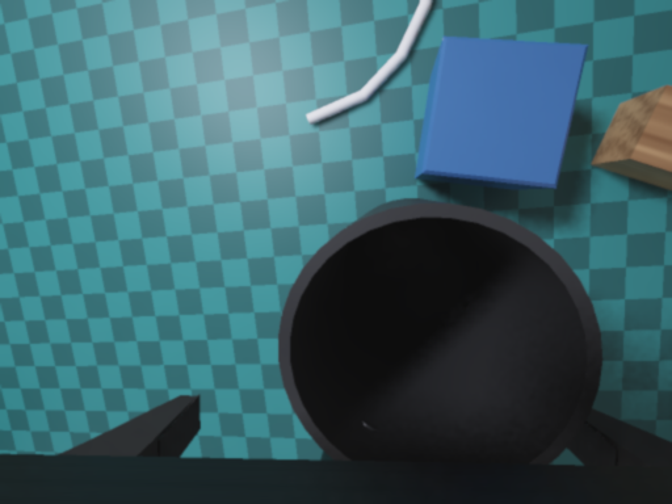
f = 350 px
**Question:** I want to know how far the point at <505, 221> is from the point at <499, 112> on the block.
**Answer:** 66 mm

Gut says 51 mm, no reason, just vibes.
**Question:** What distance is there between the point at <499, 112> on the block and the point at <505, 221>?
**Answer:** 66 mm

